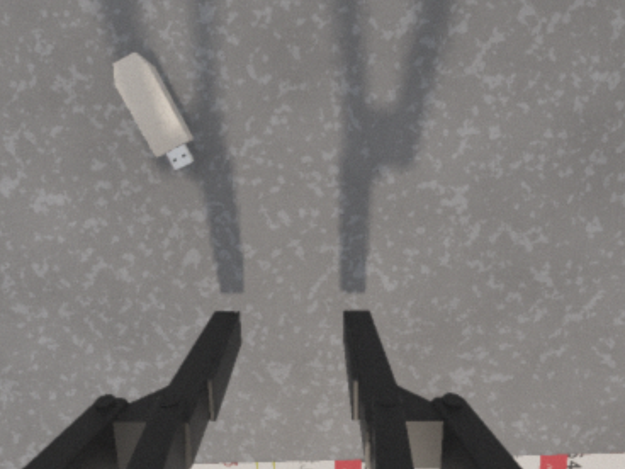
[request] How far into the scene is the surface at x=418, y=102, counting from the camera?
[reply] ~15 centimetres
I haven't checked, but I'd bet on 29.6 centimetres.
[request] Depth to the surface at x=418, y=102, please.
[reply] ~15 centimetres
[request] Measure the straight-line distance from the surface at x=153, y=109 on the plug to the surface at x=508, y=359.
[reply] ~16.2 centimetres
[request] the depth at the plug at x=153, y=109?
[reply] ~14.6 centimetres
